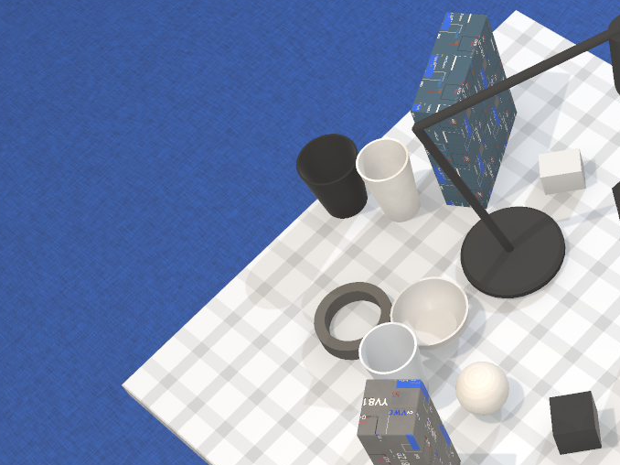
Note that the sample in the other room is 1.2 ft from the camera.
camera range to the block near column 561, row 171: 7.3 ft.
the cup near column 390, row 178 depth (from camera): 7.2 ft.
